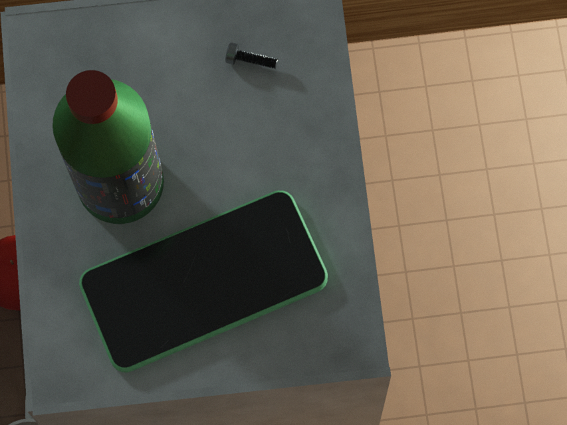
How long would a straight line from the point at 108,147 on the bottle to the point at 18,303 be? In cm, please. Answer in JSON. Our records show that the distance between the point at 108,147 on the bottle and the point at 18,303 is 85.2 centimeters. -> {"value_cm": 85.2}
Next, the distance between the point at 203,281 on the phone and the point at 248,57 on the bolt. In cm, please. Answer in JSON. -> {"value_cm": 20.1}
